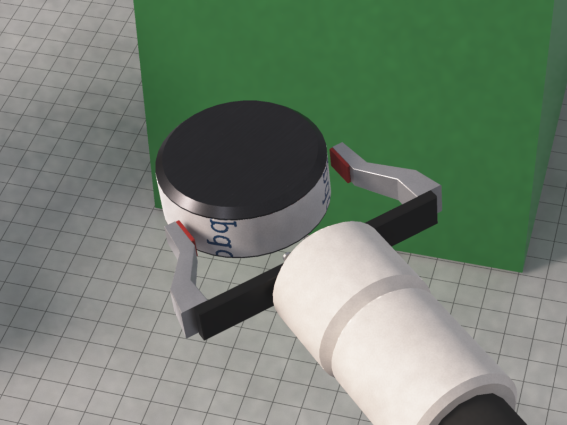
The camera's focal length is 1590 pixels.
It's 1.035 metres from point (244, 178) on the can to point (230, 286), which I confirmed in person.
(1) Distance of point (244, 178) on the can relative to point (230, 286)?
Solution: 1.035 metres.
